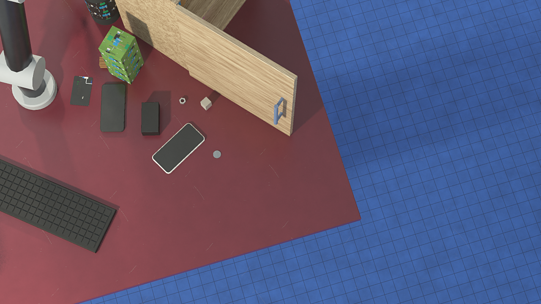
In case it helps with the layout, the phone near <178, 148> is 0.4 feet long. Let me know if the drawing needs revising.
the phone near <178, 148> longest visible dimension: 0.4 feet
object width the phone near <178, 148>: 0.2 feet
